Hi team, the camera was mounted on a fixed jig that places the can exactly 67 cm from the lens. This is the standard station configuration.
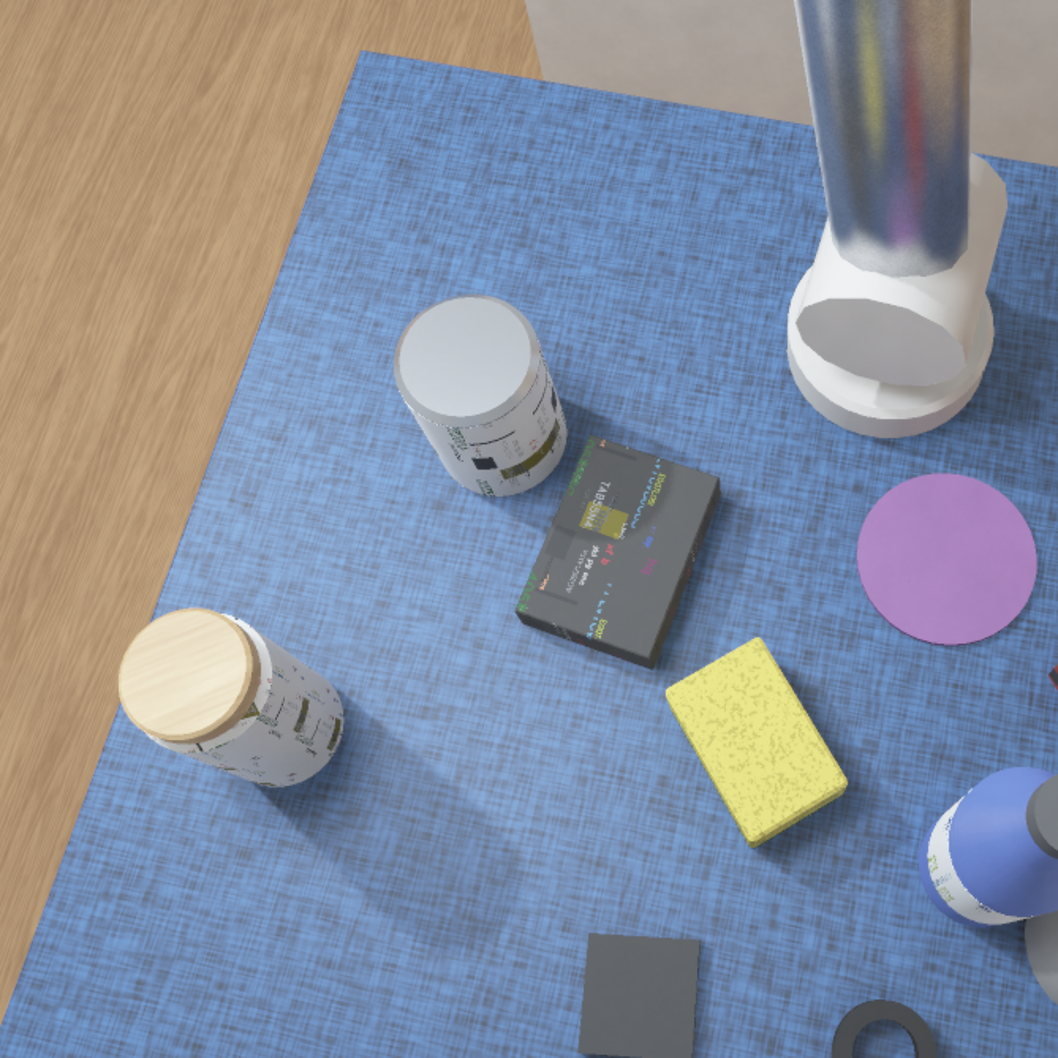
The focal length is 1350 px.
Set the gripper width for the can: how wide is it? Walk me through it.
Depth ≈ 67.0 cm (your figure)
Edge pixels: (421, 427), (545, 364)
Apparent span = sqrt((545 - 421)^2 + (427 - 364)^2) = 139 px
Actual span = depth * apparent span / focal length = 67.0 * 139 / 1350 = 6.9 cm
